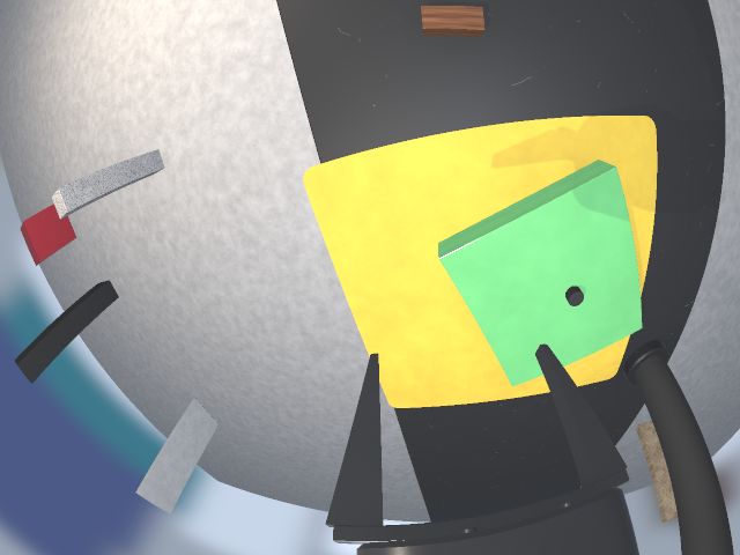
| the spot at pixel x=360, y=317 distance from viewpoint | 39.1 centimetres. |
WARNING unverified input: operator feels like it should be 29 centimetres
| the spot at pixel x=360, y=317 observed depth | 39.1 centimetres. |
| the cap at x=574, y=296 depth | 26.3 centimetres. |
